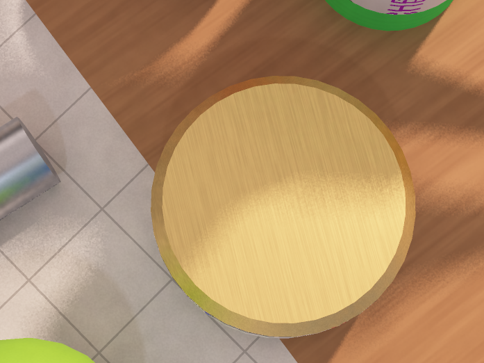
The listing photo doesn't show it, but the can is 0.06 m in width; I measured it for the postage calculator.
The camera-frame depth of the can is 0.18 m.
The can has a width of 0.06 m.
